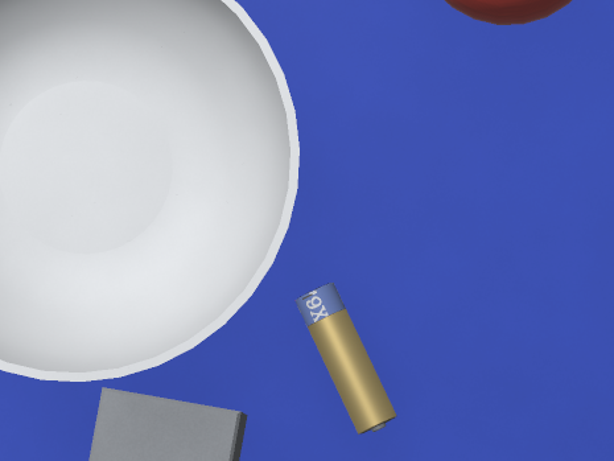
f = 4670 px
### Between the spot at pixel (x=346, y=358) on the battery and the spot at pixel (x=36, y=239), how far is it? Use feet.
0.4

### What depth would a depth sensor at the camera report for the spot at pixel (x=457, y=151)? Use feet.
5.2

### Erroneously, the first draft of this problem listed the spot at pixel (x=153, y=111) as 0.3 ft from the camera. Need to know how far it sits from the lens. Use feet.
5.2

